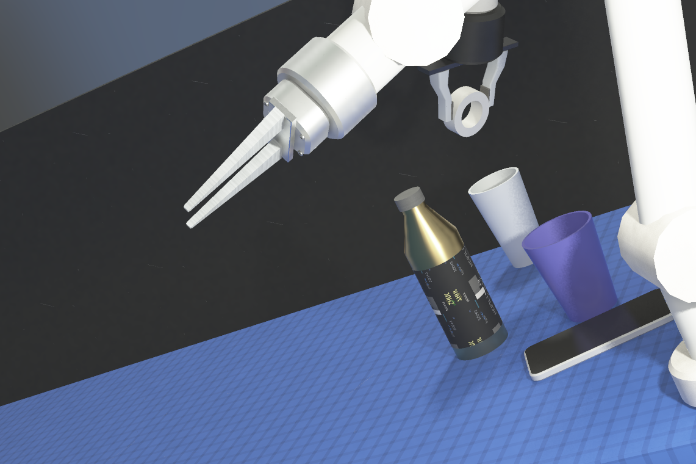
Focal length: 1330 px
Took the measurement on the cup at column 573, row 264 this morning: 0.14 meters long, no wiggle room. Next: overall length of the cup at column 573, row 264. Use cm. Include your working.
True span = 14.0 cm (your figure)
So the length is 14.0 cm.
